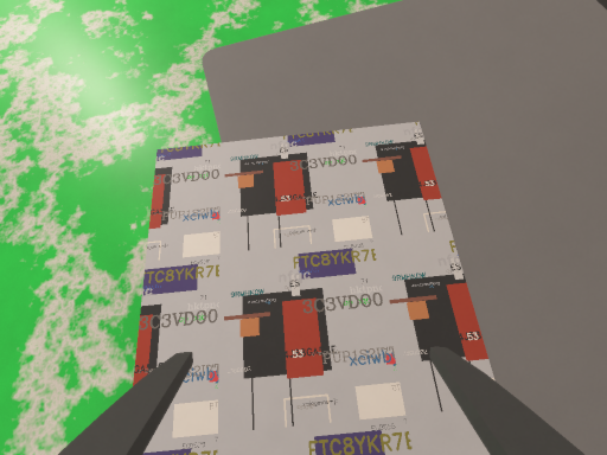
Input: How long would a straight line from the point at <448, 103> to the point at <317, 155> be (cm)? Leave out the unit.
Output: 11.7
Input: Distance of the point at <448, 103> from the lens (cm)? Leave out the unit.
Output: 24.9
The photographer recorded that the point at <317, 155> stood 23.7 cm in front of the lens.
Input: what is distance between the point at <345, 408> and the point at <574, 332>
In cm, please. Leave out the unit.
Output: 14.3
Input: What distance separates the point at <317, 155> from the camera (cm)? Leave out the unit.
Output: 23.7
